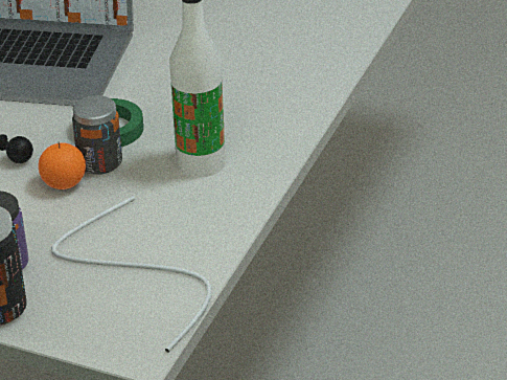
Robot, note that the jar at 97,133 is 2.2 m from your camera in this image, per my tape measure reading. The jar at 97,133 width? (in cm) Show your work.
Distance from the camera = 220.0 cm (as stated)
Endpoints: (75, 137), (119, 132)
Span in the image = sqrt((119 - 75)^2 + (137 - 132)^2) = 44 px
Focal length: about 1450 px
Real span = distance from the camera * span in the image / focal length = 220.0 * 44 / 1450 = 6.7 cm
